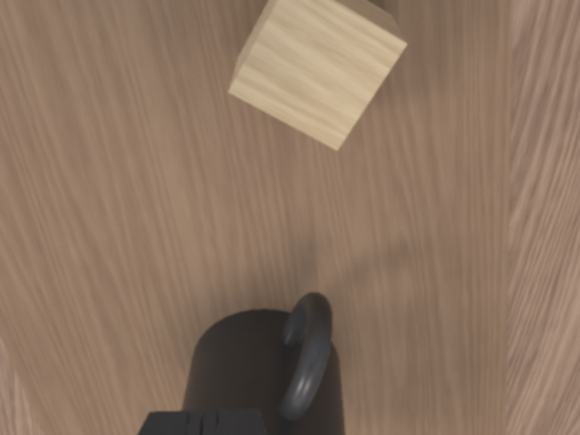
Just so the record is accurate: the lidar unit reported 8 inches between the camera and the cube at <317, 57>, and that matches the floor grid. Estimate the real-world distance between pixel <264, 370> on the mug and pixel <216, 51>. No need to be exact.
About 5 inches.
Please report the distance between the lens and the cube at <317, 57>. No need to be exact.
8 inches.
